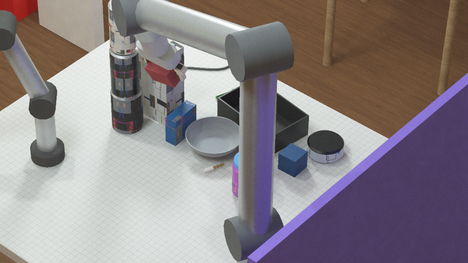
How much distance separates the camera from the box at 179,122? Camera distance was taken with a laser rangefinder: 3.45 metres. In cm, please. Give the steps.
Distance = 345.0 cm (as stated)
No estimate is needed, so the answer is 345.0 cm.
